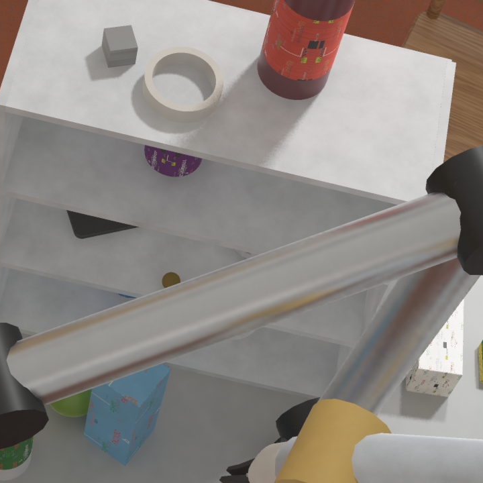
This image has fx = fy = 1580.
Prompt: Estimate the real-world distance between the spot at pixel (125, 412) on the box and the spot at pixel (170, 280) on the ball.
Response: 0.19 meters

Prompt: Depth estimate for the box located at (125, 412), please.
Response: 2.1 meters

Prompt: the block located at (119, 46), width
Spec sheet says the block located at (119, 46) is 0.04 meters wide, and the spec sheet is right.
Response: 0.04 meters

